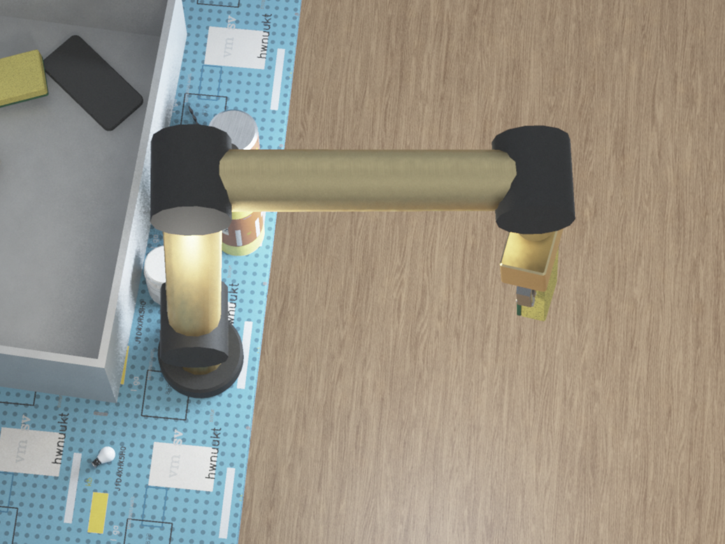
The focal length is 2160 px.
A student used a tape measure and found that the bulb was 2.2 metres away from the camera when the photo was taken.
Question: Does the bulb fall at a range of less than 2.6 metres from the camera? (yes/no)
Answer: yes

